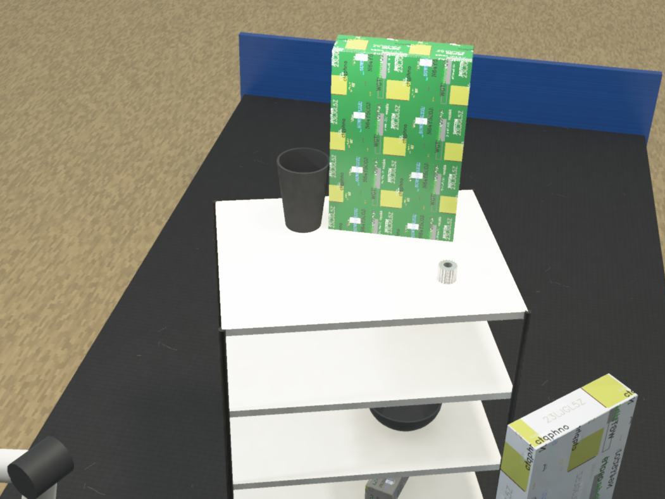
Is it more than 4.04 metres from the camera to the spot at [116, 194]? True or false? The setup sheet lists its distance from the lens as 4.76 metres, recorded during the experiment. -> True
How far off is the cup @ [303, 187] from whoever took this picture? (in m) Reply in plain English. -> Depth: 1.84 metres.
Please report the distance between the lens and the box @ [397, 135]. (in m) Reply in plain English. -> The camera is 1.79 metres from the box @ [397, 135].
